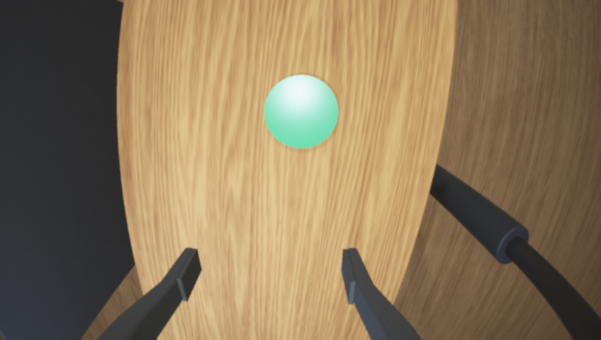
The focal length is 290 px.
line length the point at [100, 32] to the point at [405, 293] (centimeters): 183.7
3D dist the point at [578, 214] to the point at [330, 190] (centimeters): 228.4
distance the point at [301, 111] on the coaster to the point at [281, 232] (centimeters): 19.2
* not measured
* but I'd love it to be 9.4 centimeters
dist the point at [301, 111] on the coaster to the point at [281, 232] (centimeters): 19.2
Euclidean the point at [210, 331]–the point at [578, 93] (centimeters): 218.8
